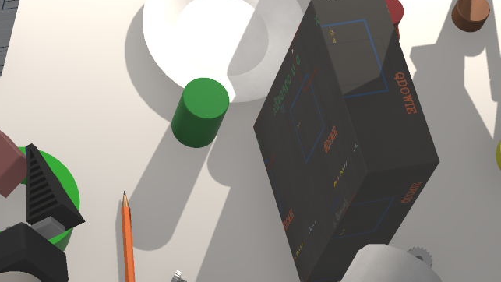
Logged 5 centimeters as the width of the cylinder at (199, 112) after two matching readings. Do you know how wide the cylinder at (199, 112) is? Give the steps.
Physical size = 5.0 cm (your figure)
No estimate is needed, so the answer is 5.0 cm.
